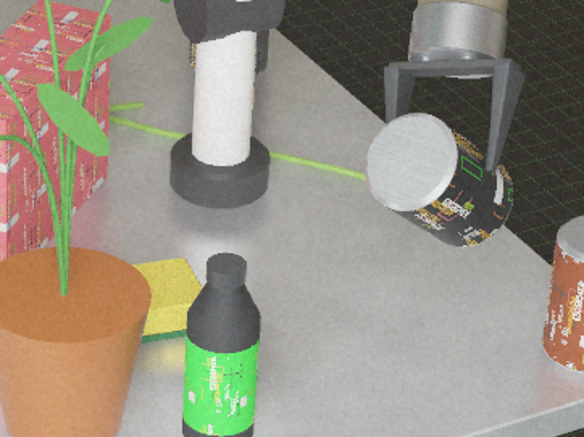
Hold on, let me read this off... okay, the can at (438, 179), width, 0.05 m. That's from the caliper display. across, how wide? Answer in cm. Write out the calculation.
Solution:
Physical size ≈ 5.0 cm (from the question)
No estimate is needed, so the answer is 5.0 cm.
